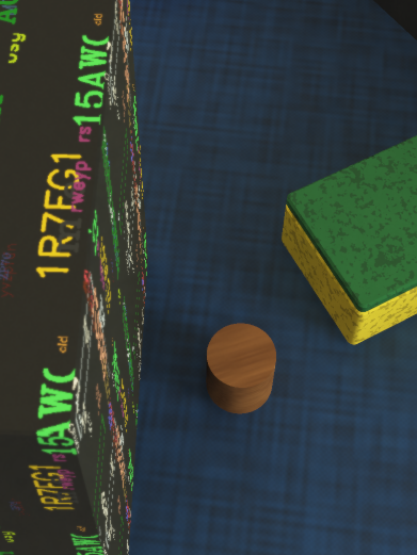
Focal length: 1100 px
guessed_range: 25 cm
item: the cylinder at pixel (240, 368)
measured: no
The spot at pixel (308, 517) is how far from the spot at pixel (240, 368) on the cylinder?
6.3 cm.

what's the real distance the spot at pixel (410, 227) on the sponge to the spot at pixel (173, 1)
19.2 cm.

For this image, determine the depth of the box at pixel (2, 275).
25.4 cm.

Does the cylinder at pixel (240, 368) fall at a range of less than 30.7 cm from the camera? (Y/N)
N.

